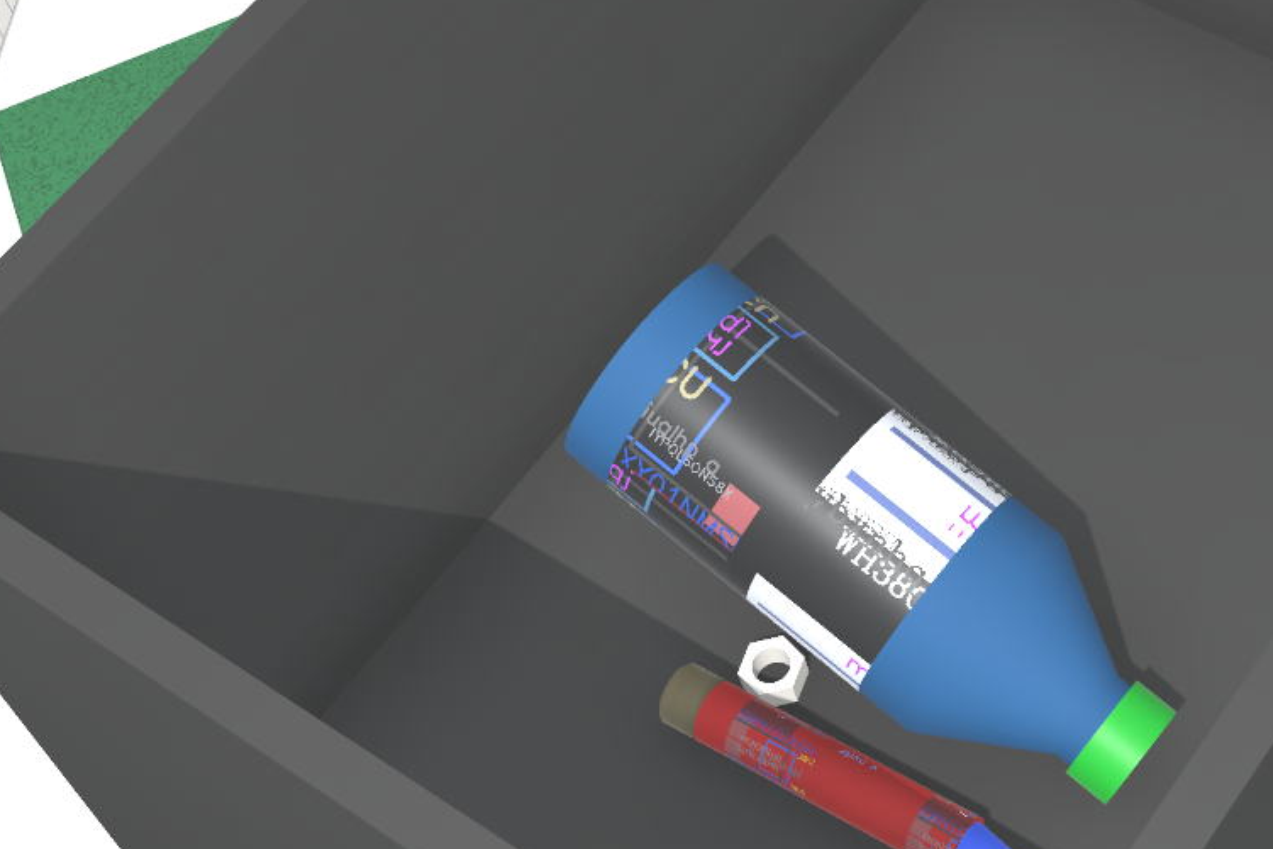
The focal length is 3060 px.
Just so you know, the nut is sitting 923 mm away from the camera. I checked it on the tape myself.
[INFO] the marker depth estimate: 878 mm
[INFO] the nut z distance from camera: 923 mm
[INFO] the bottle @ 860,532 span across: 70 mm
